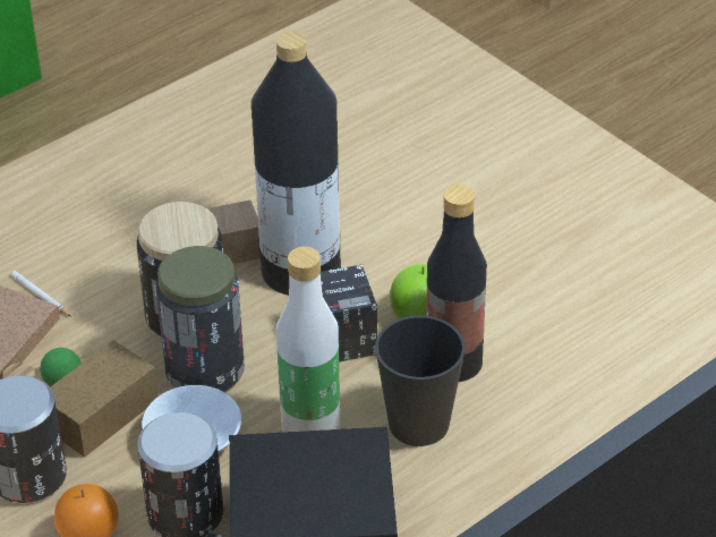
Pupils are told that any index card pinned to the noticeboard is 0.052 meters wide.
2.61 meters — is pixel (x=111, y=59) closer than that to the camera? no
